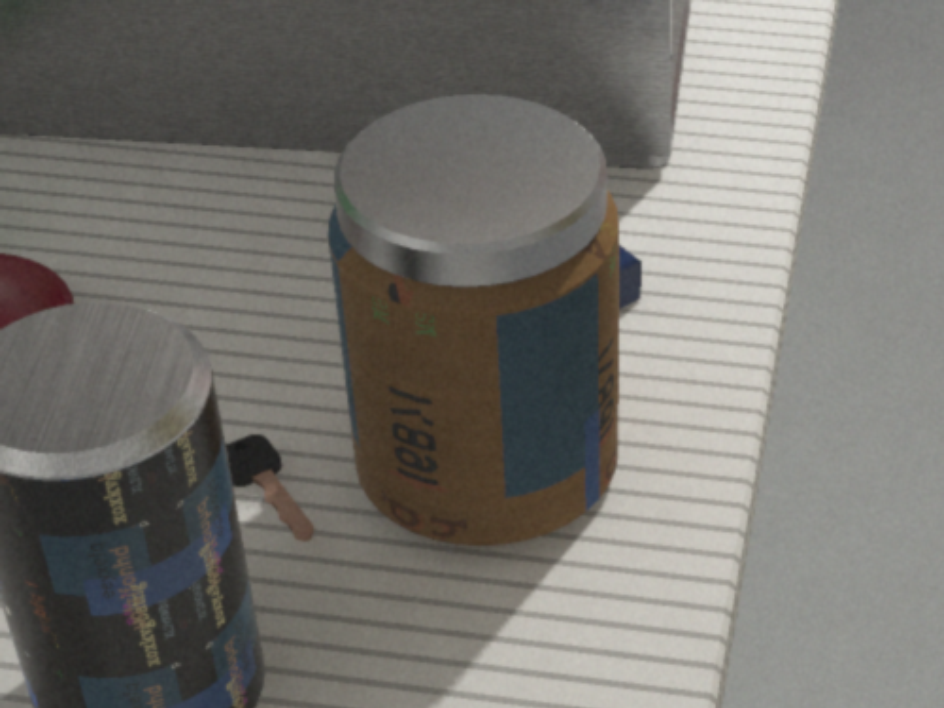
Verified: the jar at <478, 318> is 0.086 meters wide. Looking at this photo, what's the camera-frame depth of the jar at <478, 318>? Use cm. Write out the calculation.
Actual size = 8.6 cm, as given
Opposite edges: (338, 320), (618, 320)
Size in the image = 618 - 338 = 280 px
Focal length ≈ 2010 px
Depth = focal length × actual size / size in the image = 2010 × 8.6 / 280 = 61.7 cm
